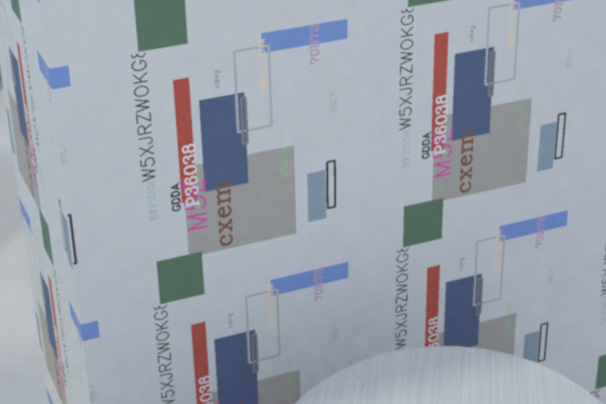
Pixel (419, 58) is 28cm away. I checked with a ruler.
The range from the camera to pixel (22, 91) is 28.7cm.
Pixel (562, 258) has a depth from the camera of 32.2cm.
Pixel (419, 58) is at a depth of 28cm.
